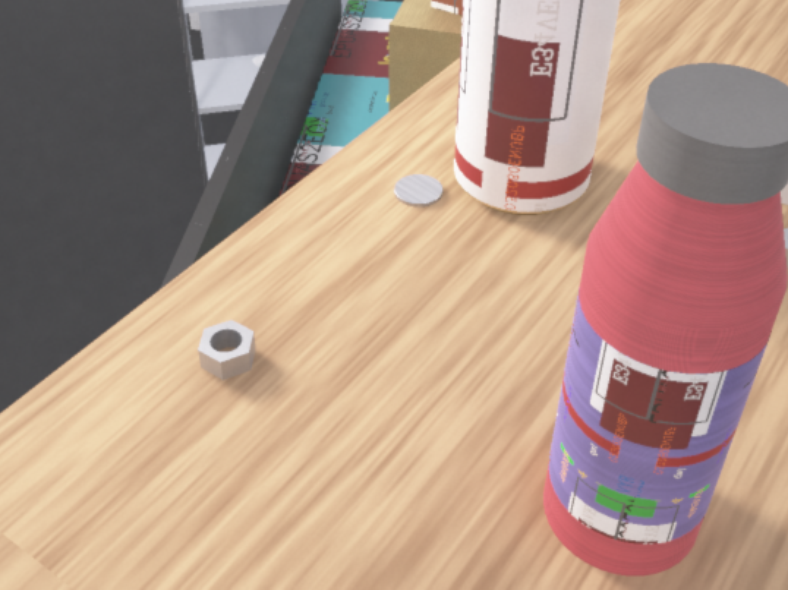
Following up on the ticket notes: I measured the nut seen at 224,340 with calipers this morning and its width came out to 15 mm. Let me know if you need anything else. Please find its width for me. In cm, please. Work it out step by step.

Physical size ≈ 1.5 cm, as given
No estimate is needed, so the answer is 1.5 cm.
